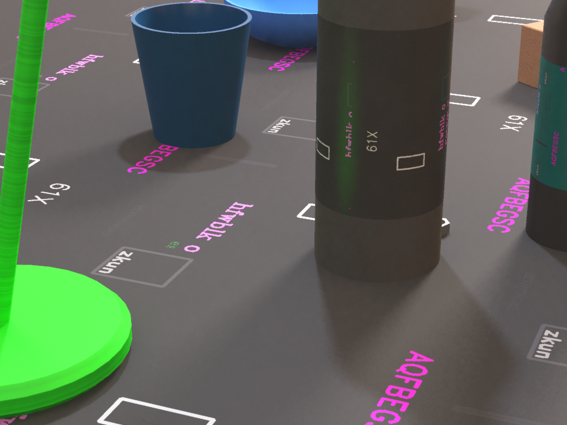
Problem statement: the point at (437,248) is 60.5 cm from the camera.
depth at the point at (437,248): 60.5 cm.
